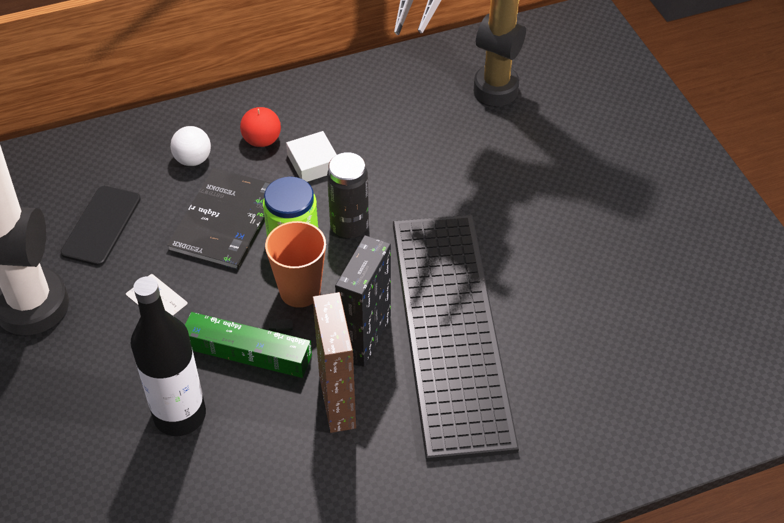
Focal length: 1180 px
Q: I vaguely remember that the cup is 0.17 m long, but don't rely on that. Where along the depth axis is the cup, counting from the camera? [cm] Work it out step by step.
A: True size ≈ 13.3 cm
Opposite edges: (295, 221), (295, 307)
Apparent size = 307 - 221 = 86 px
Distance = focal length · true size / apparent size = 1180 · 13.3 / 86 = 182.5 cm
